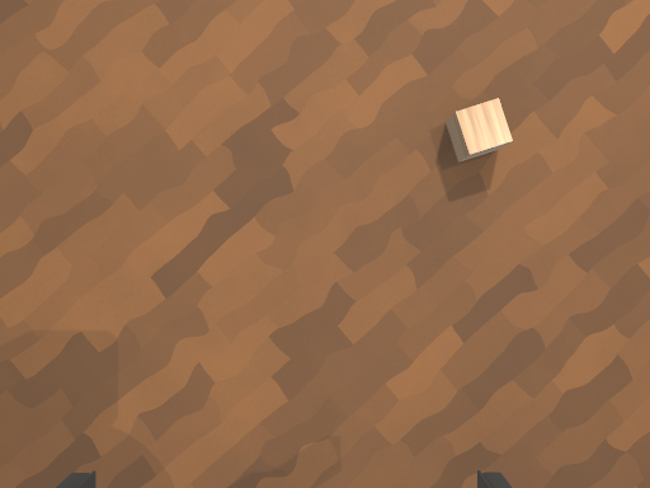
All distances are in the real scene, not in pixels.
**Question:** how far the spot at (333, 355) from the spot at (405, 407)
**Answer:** 3.6 centimeters.

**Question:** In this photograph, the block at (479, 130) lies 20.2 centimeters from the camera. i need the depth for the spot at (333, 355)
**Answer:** 21.7 centimeters.

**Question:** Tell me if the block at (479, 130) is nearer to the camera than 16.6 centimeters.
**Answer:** No.

